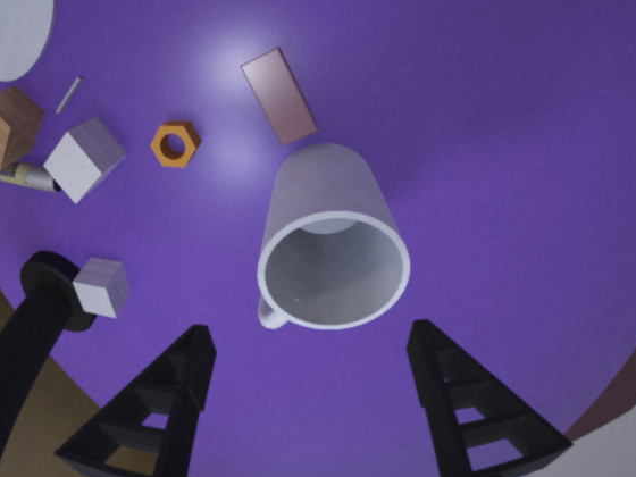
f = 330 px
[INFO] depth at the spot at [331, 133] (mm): 190
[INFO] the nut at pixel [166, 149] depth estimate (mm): 184
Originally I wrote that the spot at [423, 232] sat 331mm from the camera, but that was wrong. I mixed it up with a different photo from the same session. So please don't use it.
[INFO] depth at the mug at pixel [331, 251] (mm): 207
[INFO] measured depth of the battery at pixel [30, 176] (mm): 174
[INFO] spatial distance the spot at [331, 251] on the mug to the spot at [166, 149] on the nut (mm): 121
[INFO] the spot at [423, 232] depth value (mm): 231
